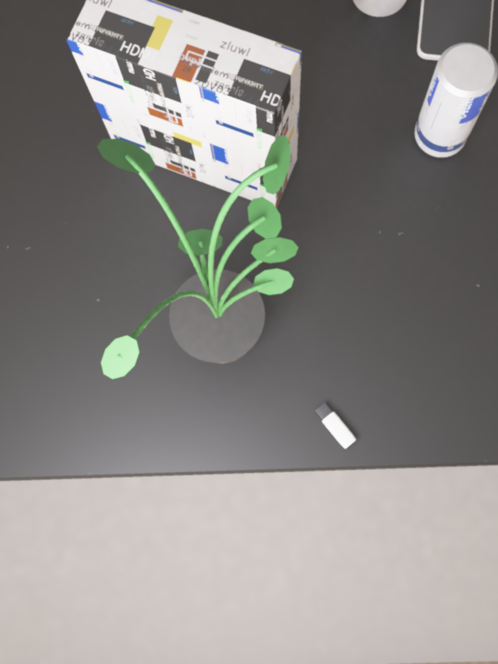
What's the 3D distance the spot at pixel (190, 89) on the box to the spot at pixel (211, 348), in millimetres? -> About 222 mm.
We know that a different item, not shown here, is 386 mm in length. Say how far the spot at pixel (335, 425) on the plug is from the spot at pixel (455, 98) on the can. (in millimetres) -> Around 315 mm, point to point.
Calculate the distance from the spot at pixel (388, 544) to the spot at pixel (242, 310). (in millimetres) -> Approximately 1002 mm.
